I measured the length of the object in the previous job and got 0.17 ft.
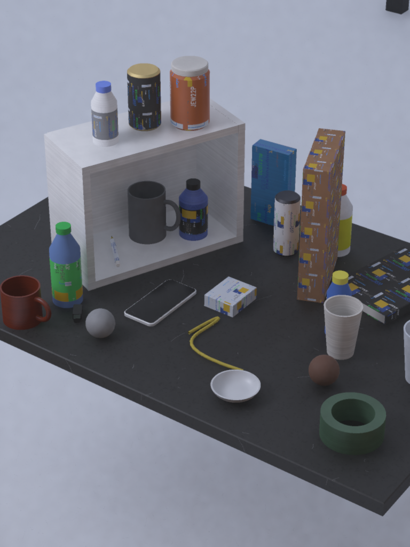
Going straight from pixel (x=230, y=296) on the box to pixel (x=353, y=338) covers 0.9 ft.
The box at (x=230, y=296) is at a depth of 8.8 ft.
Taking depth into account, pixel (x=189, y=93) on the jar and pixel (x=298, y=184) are 6.4 ft apart.
